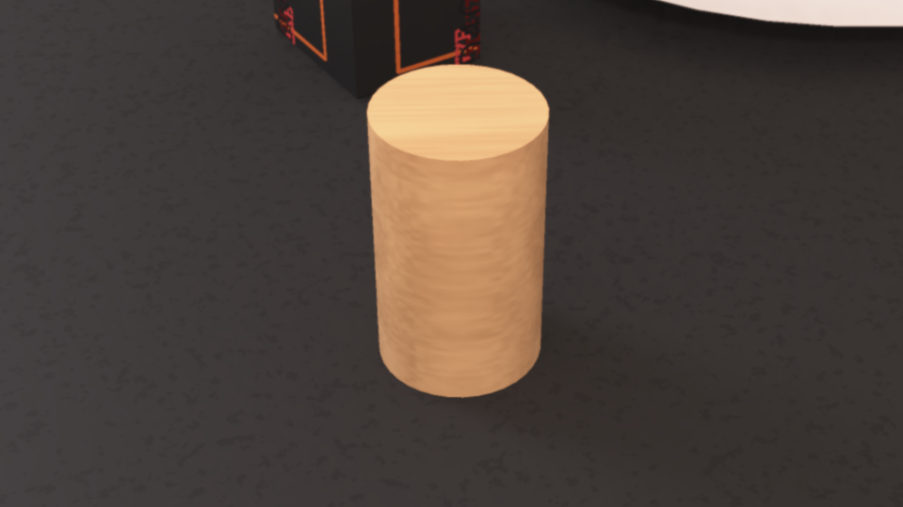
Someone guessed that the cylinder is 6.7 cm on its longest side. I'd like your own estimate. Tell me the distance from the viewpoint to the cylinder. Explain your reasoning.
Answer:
Physical span ≈ 6.6 cm
Edges: (458, 65), (458, 396)
Apparent span = 396 − 65 = 331 px
Focal length ≈ 1430 px
Distance = focal length × physical span / apparent span = 1430 × 6.6 / 331 = 28.5 cm
